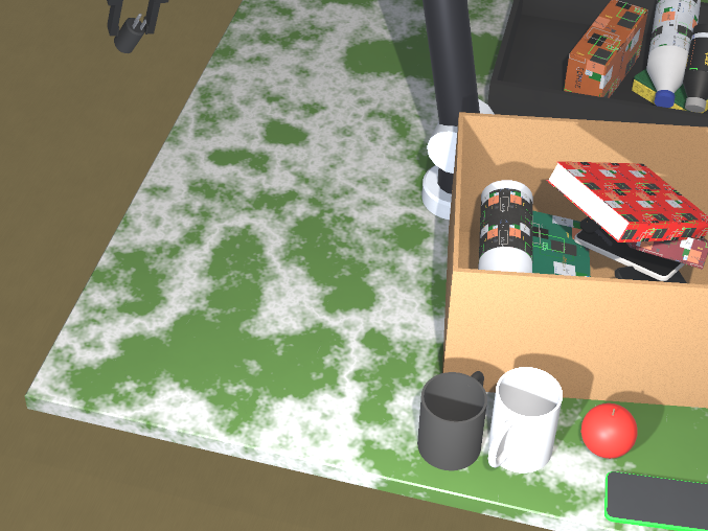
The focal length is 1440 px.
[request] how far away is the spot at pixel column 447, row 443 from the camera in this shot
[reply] 176 centimeters.
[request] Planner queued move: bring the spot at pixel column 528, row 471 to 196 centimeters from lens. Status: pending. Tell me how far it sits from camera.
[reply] 180 centimeters.
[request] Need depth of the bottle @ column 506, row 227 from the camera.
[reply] 188 centimeters.
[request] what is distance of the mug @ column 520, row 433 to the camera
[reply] 174 centimeters.
